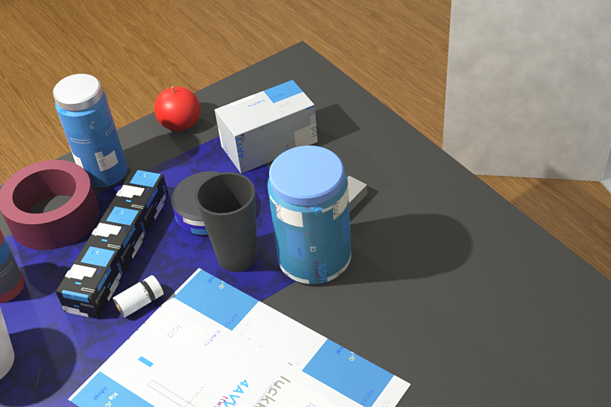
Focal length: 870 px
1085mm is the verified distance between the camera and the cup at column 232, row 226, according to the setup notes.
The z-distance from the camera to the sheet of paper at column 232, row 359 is 1068mm.
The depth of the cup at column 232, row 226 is 1085mm.
